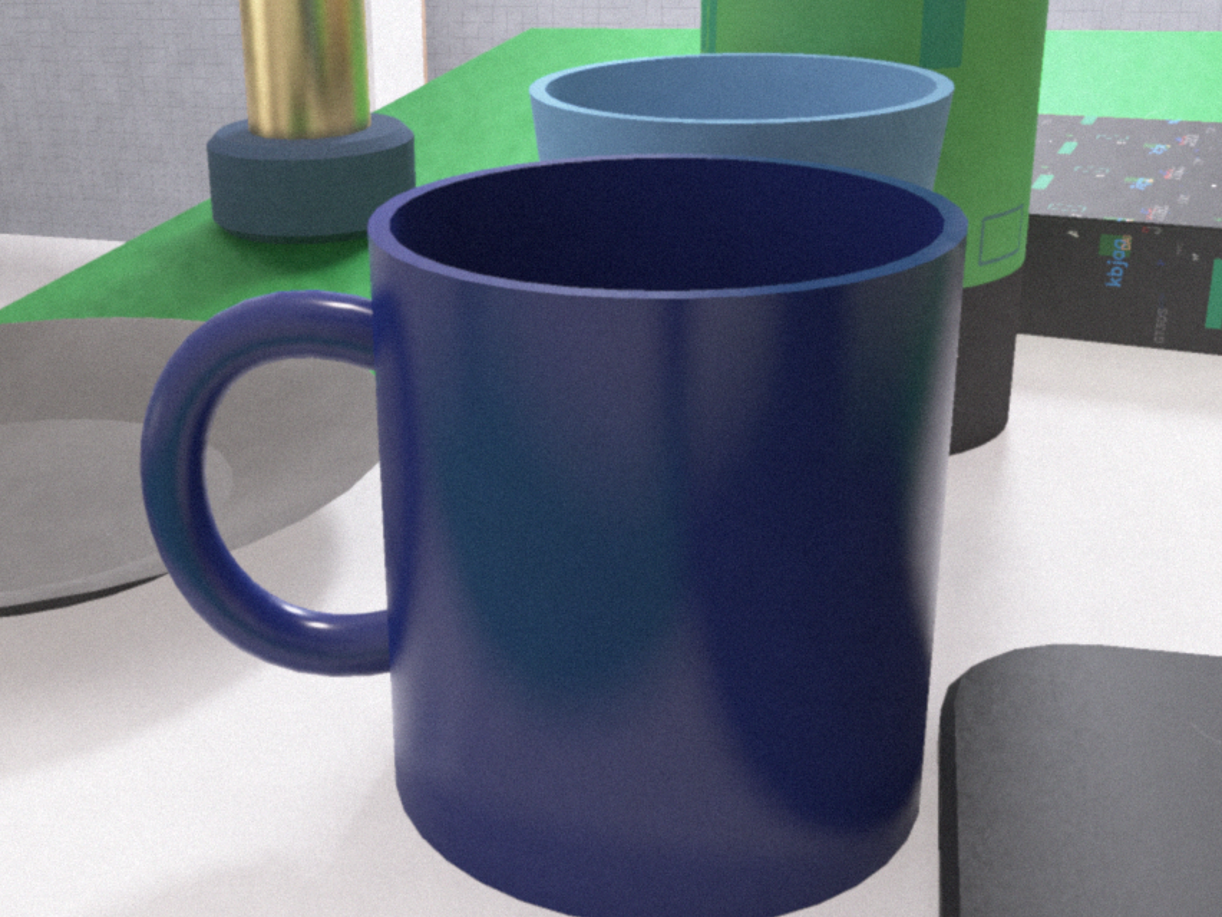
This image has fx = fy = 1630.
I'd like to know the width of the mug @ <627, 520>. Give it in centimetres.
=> 11.5 cm
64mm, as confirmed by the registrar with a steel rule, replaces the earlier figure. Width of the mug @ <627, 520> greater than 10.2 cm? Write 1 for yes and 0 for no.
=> 0
